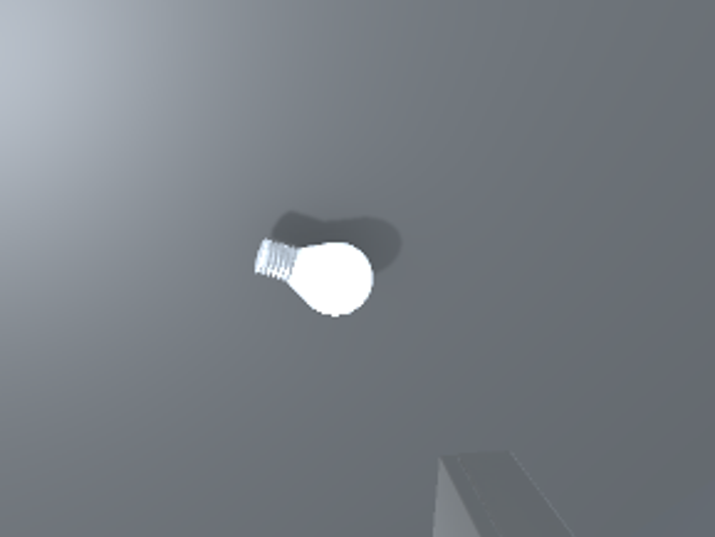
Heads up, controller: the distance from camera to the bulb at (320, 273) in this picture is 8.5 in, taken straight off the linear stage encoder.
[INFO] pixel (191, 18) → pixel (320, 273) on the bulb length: 2.5 in
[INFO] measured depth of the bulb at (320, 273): 8.5 in
